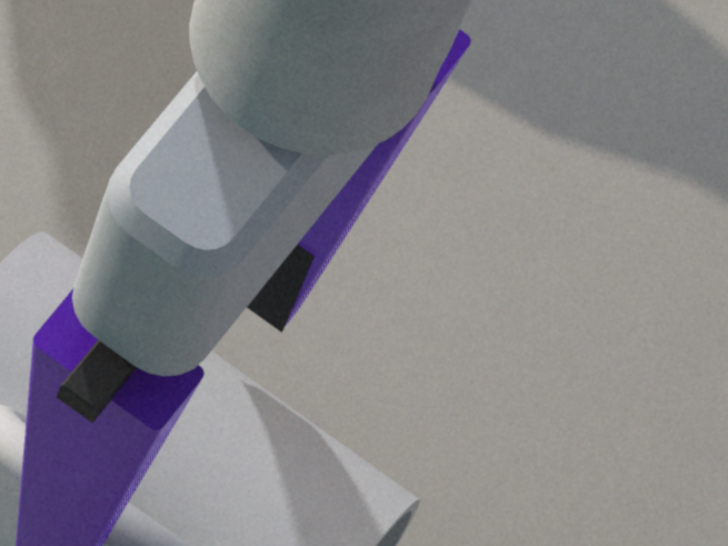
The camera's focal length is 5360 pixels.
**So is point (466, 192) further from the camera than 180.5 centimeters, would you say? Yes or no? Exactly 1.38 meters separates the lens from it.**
no

